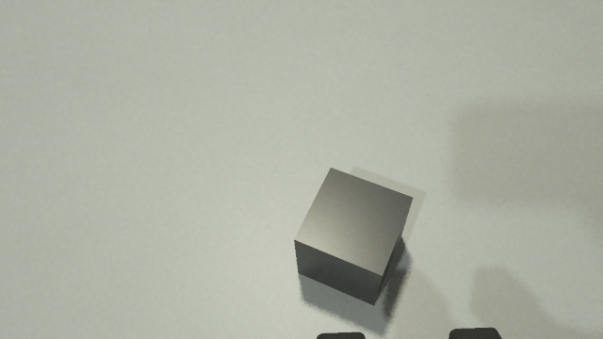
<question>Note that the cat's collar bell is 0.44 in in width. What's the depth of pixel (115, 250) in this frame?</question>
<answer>8 in.</answer>
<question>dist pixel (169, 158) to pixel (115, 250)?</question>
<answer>1.9 in.</answer>
